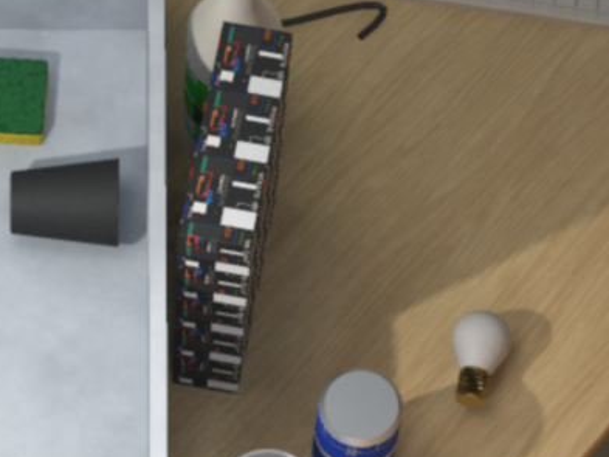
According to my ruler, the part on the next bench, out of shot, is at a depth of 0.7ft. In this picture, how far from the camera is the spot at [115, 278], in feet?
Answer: 8.5ft
